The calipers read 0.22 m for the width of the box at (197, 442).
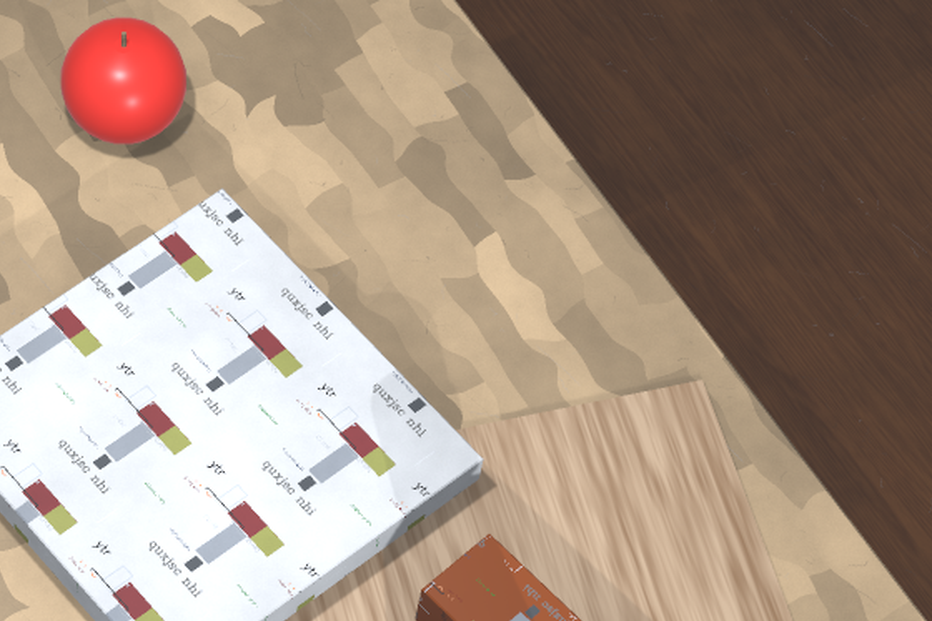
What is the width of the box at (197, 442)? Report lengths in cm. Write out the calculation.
Real size = 22.0 cm, as given
So the width is 22.0 cm.
